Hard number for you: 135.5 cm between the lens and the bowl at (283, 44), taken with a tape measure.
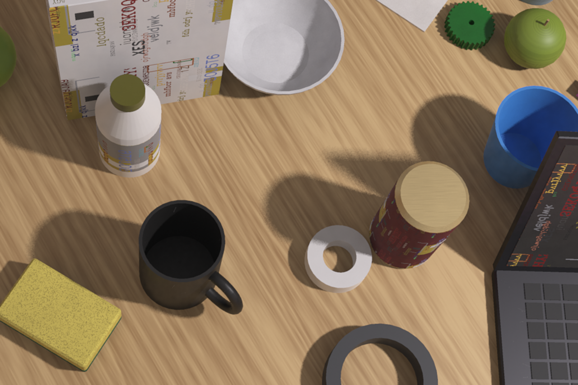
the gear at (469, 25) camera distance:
138.5 cm
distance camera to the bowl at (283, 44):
135.5 cm
